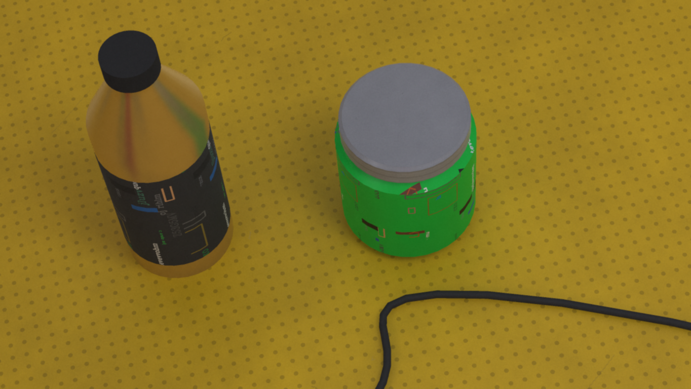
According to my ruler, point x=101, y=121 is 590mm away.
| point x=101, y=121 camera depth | 590mm |
